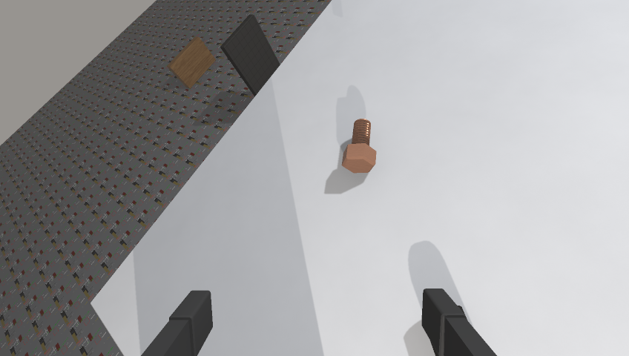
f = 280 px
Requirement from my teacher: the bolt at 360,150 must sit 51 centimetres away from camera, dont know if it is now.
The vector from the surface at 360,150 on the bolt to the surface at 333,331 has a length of 16.6 centimetres.
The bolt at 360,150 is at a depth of 27.9 centimetres.
